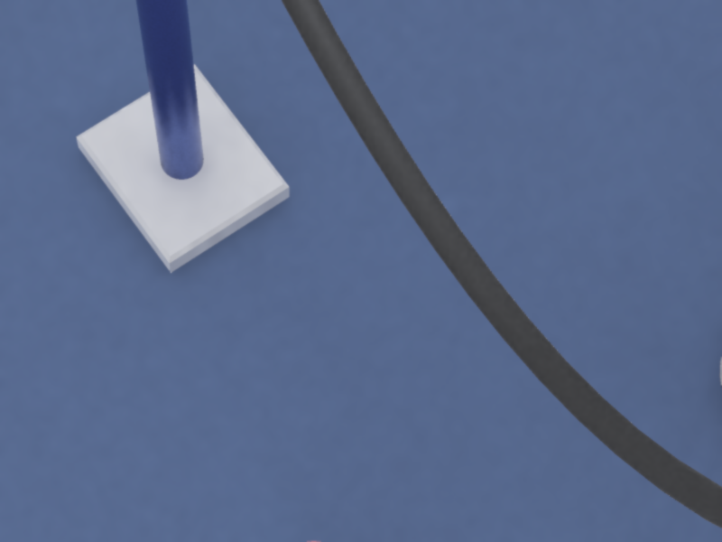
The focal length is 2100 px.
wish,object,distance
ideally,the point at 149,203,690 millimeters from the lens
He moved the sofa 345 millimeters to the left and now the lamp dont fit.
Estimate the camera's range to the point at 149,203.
Roughly 955 millimeters.
